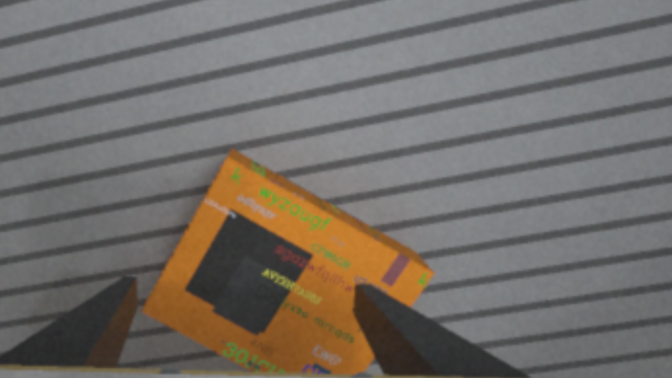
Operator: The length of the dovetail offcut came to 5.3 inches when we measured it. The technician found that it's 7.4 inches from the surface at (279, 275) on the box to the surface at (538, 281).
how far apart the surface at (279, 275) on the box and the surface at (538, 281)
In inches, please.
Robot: 7.4 inches
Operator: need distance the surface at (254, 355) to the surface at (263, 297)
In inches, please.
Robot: 1.7 inches
